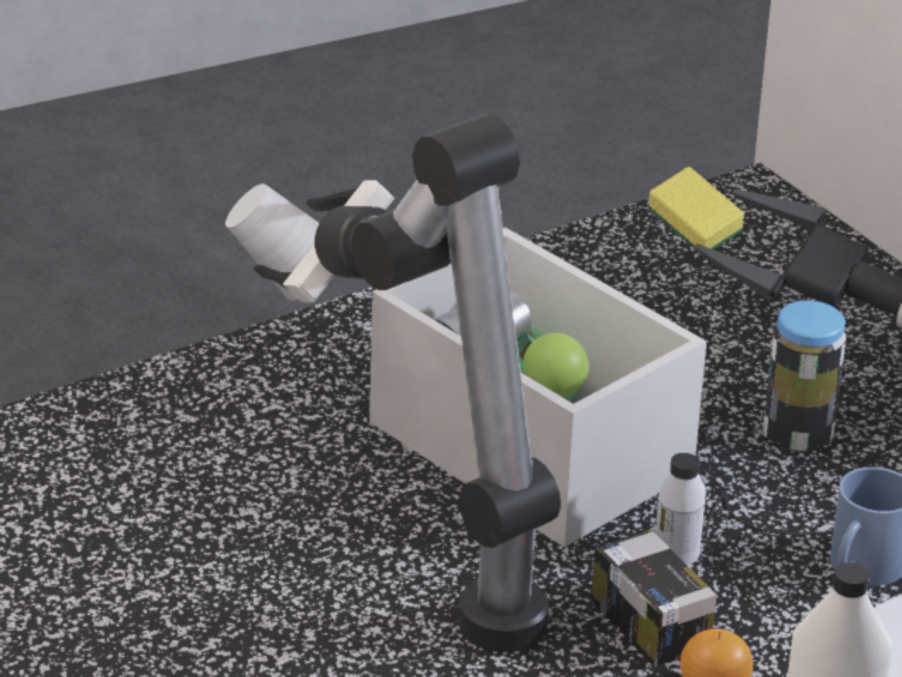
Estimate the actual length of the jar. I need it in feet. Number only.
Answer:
0.5
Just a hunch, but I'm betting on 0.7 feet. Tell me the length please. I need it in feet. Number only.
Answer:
0.5
